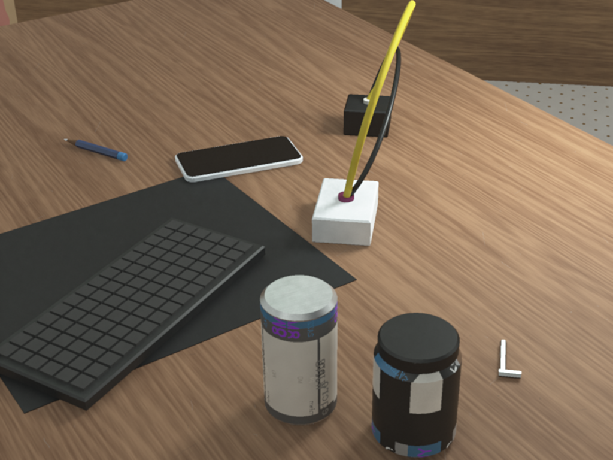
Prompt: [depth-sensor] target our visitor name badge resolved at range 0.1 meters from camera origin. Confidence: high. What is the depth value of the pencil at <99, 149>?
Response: 1.36 meters

